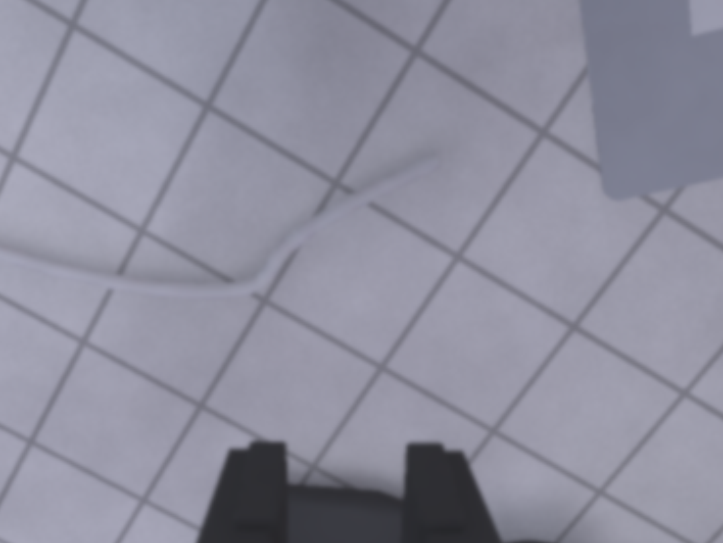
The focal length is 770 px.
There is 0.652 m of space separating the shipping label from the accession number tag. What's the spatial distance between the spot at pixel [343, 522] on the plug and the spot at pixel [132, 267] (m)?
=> 0.077 m
